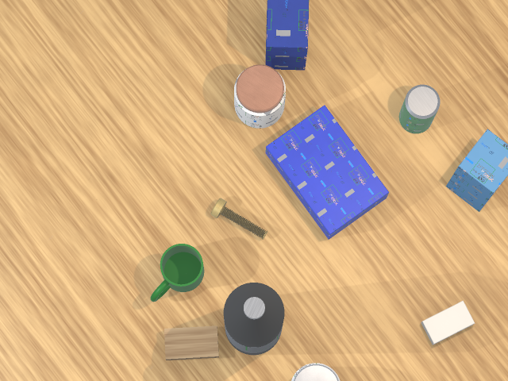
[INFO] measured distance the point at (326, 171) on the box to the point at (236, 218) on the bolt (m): 0.16
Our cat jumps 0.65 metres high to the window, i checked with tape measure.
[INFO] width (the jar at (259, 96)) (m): 0.08
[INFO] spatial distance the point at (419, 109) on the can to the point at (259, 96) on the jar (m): 0.24
